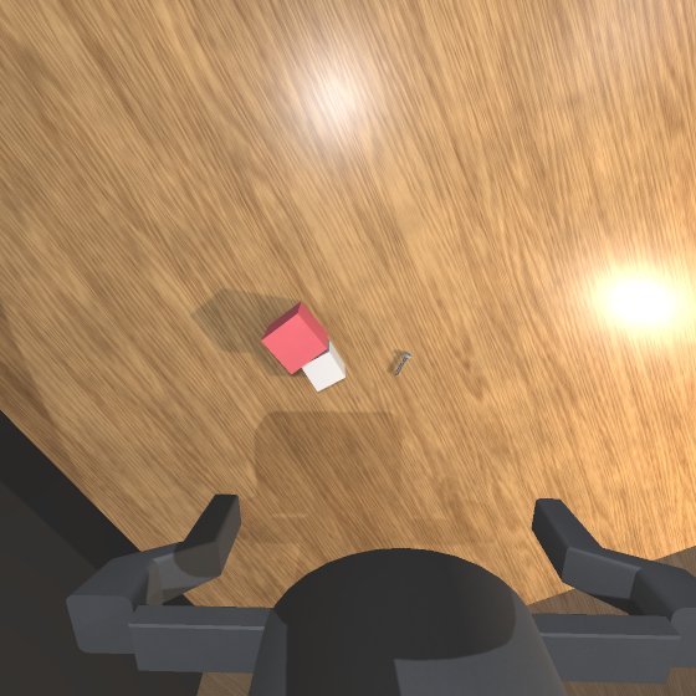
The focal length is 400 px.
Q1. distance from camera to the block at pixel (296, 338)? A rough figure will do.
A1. 14 inches

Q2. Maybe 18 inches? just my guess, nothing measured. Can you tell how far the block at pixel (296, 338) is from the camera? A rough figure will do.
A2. 14 inches

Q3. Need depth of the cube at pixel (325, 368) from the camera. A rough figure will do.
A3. 15 inches

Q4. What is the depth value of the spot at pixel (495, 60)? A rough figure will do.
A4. 13 inches

